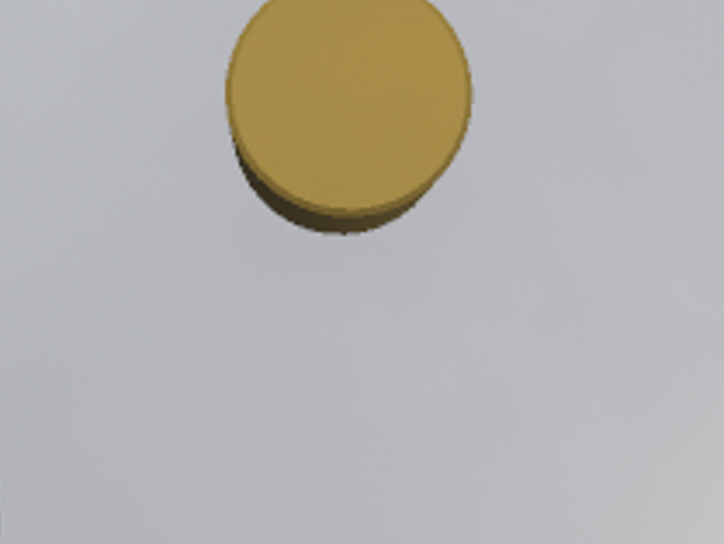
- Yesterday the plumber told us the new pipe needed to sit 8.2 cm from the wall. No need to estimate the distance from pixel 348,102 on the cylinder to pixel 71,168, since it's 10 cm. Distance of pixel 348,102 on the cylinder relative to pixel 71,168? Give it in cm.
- 10 cm
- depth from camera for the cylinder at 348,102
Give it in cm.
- approx. 44.8 cm
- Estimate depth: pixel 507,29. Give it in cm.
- approx. 52.2 cm
